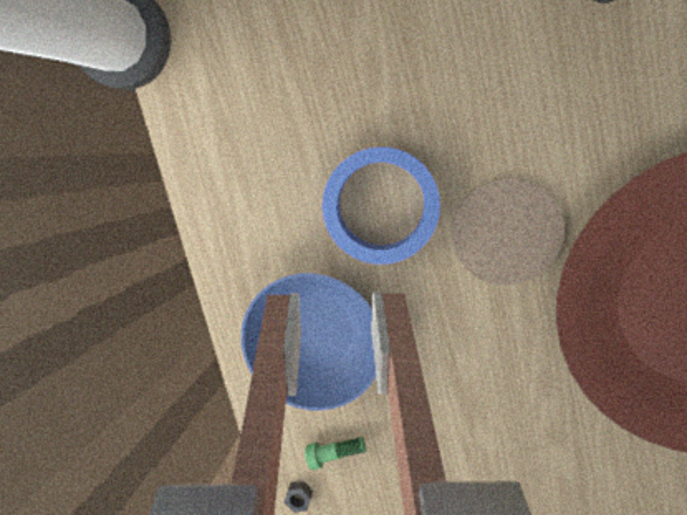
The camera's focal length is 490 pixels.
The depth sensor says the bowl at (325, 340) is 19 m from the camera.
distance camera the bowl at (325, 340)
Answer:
That 19 m doesn't fit this picture. I'd estimate 18.9 inches.
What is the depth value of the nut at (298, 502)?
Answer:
approximately 20.5 inches
